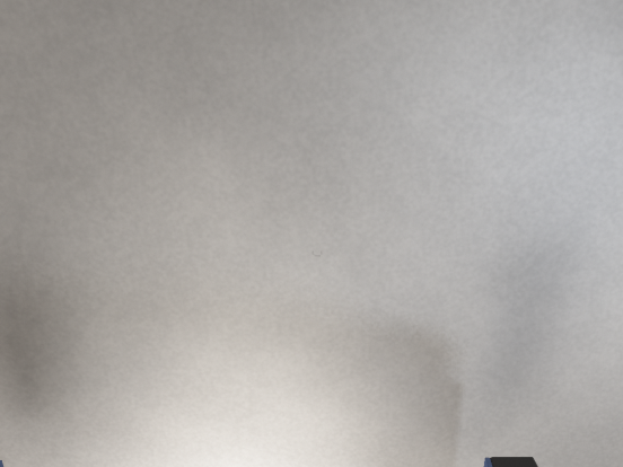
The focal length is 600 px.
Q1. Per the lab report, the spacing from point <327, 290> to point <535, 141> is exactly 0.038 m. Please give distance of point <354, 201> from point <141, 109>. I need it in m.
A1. Around 0.033 m

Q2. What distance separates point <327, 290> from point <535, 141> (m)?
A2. 0.038 m

